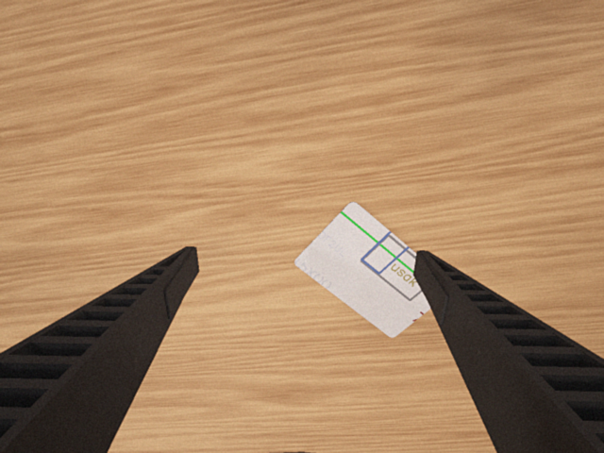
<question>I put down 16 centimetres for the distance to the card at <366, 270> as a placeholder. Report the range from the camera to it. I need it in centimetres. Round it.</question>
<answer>~21 centimetres.</answer>
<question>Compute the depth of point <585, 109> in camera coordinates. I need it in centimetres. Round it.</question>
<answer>~16 centimetres.</answer>
